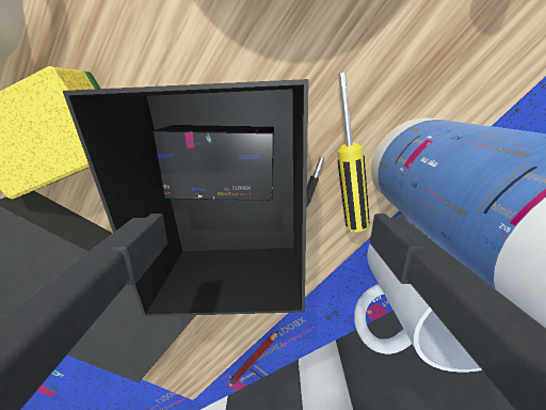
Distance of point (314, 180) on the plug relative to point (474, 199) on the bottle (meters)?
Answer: approx. 0.111m
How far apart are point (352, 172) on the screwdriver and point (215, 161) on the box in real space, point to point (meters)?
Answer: approx. 0.1m
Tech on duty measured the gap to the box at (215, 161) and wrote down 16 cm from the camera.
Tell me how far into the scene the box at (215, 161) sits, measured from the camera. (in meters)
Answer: 0.16m
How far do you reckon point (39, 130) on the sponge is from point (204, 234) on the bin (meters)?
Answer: approx. 0.133m
